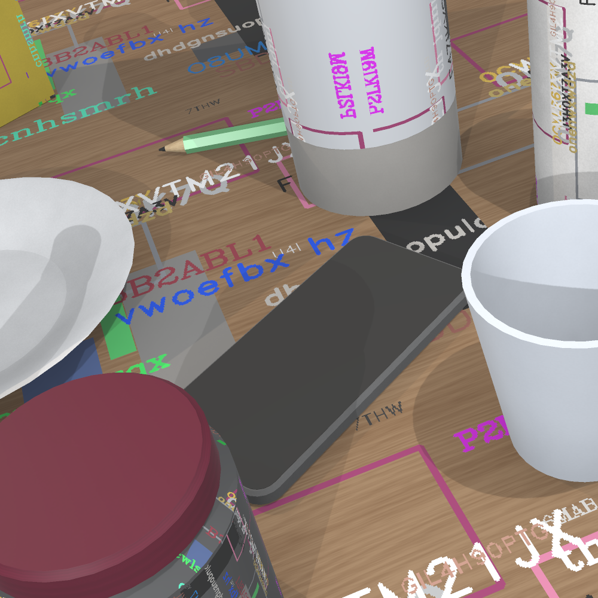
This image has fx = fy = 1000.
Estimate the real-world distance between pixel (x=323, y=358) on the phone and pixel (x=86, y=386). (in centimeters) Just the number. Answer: 14
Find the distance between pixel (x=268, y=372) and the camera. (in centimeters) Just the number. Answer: 42.1
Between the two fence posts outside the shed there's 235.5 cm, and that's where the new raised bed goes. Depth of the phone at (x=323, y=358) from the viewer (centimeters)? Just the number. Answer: 42.1
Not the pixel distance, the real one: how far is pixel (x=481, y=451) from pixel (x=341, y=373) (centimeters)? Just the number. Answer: 6.7
